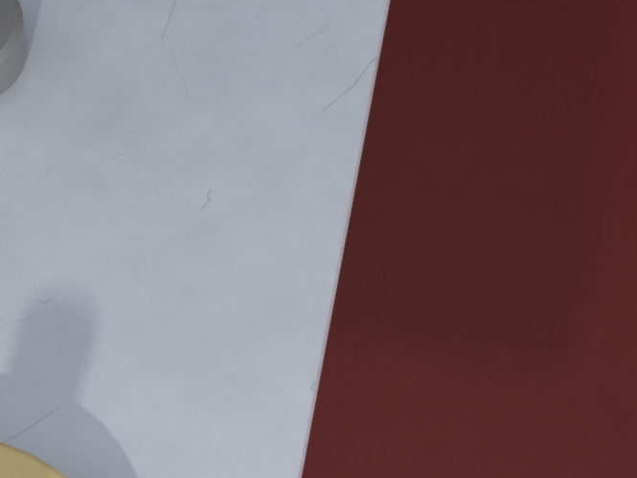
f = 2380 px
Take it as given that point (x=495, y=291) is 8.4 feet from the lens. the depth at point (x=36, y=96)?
5 feet
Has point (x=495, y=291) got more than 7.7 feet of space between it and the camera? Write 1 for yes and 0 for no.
1
